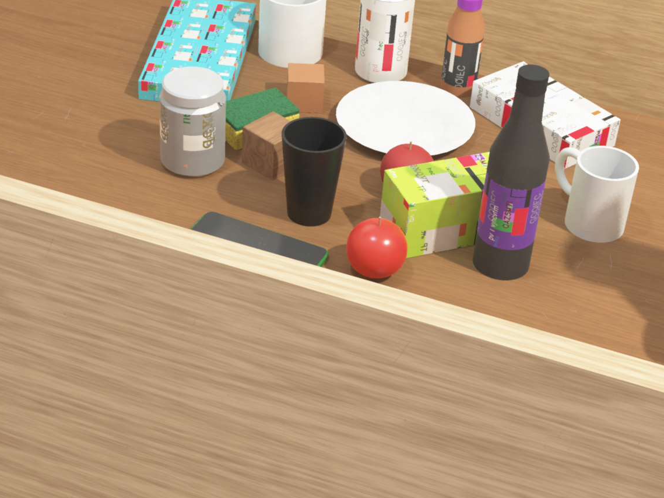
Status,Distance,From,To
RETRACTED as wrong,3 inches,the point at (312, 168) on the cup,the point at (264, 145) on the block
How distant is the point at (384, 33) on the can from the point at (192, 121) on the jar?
About 12.2 inches, straight-line.
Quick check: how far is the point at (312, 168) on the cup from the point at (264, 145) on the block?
Roughly 4.7 inches.
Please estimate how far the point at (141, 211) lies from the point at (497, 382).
Estimated: 32.5 inches.
